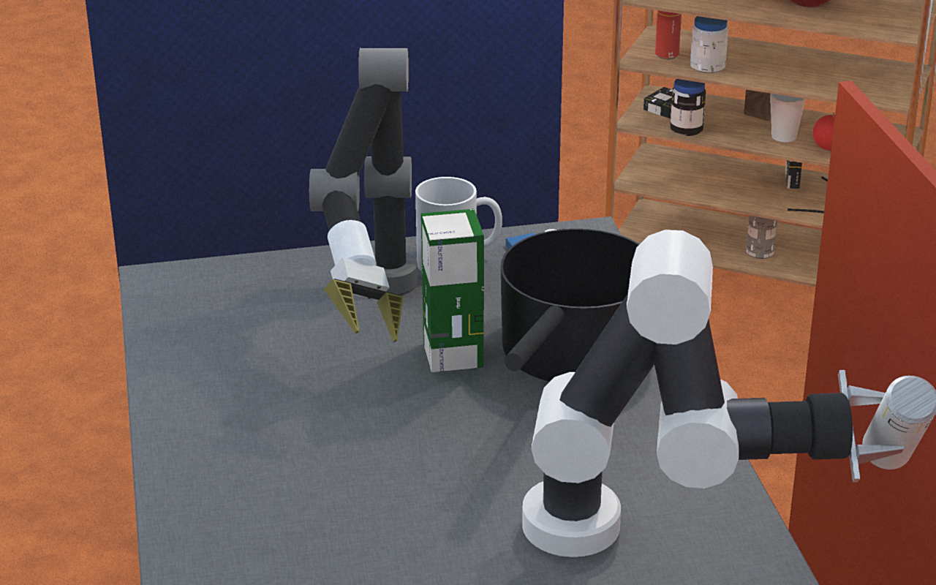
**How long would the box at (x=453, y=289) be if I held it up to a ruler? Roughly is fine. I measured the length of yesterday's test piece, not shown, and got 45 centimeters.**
20 centimeters.

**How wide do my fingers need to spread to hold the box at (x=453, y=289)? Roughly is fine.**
8 centimeters.

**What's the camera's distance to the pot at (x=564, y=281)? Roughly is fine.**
238 centimeters.

